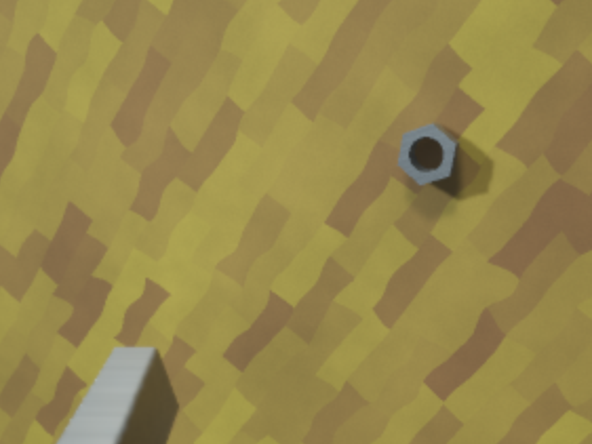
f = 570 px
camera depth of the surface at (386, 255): 0.22m.
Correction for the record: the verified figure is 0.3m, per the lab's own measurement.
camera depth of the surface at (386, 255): 0.3m.
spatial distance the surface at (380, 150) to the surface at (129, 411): 0.19m.
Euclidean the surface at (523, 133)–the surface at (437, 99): 0.05m.
